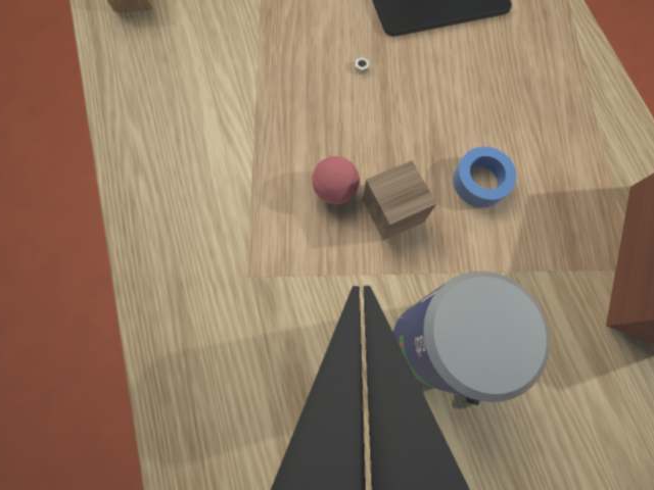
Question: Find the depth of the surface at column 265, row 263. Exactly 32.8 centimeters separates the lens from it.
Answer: It's 32.8 centimeters away.

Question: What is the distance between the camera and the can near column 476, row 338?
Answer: It's 19 centimeters away.

